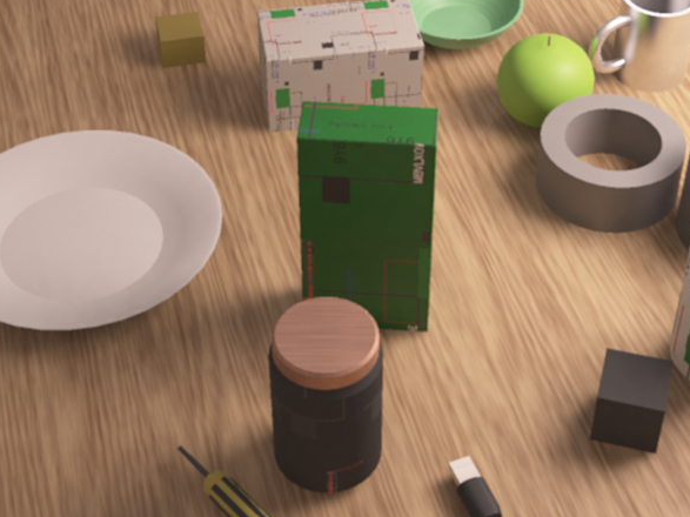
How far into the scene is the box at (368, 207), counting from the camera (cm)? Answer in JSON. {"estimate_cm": 98.9}
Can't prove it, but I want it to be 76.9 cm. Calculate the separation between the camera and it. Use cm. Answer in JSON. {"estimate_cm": 98.9}
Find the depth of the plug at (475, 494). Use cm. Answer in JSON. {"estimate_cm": 94}
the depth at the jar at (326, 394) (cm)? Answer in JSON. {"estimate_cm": 89.3}
